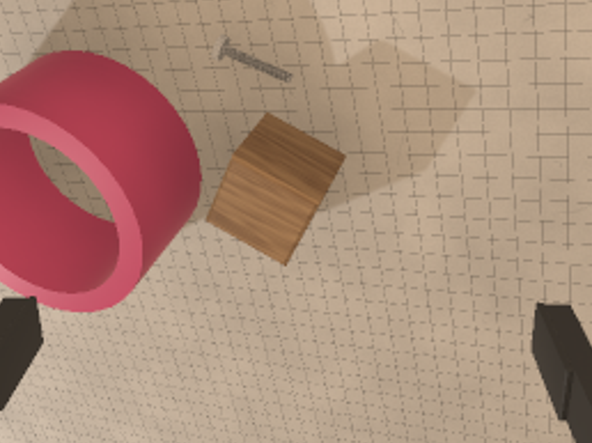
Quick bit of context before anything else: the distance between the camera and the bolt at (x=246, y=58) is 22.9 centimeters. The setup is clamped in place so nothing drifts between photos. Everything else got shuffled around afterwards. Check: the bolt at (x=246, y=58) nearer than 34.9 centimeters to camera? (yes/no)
yes

